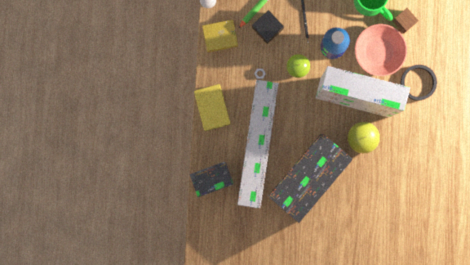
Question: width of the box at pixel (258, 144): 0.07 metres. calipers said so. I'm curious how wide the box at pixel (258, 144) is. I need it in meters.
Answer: 0.07

